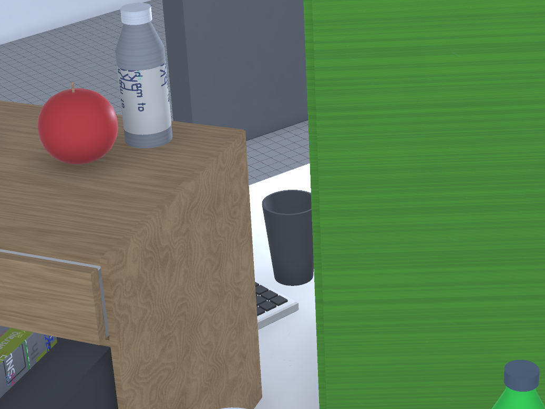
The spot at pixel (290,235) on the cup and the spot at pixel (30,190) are 19.9 inches apart.
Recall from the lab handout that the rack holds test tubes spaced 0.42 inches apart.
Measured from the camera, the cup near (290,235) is 64.5 inches away.
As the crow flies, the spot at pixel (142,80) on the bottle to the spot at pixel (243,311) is 11.1 inches.
